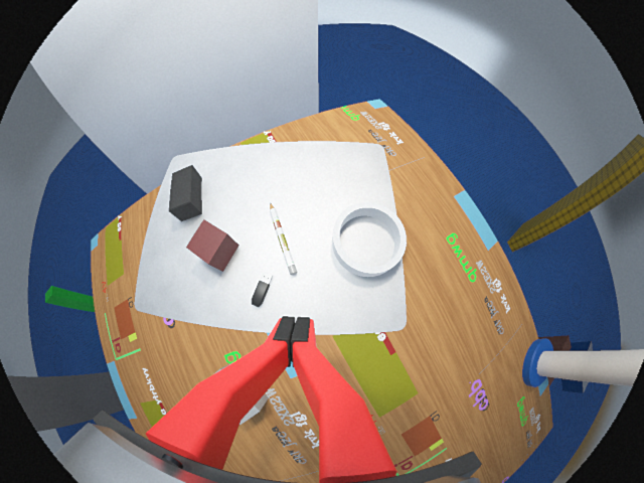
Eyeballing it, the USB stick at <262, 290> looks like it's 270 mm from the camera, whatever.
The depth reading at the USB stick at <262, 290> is 243 mm.
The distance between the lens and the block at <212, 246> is 225 mm.
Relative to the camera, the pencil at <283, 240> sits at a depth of 263 mm.
